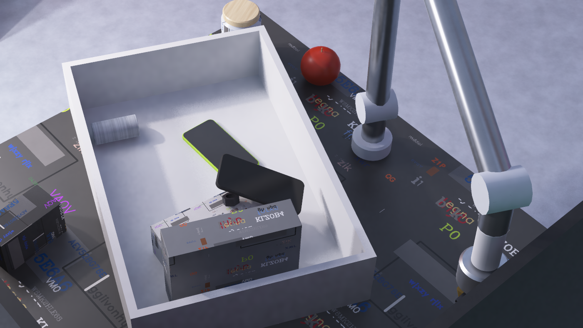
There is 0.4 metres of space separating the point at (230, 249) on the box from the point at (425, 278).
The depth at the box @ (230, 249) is 1.7 metres.
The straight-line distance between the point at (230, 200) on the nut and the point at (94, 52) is 1.6 metres.
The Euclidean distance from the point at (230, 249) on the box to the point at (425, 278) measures 0.4 metres.
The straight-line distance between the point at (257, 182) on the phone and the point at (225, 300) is 0.3 metres.
